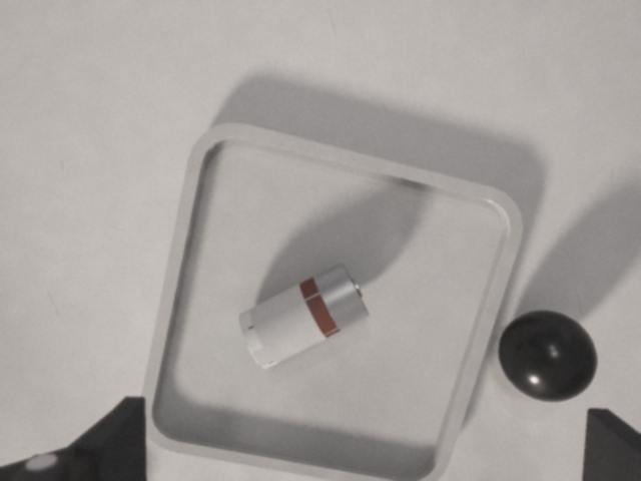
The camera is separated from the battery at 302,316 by 18.8 centimetres.
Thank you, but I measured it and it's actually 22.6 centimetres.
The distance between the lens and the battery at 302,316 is 22.6 centimetres.
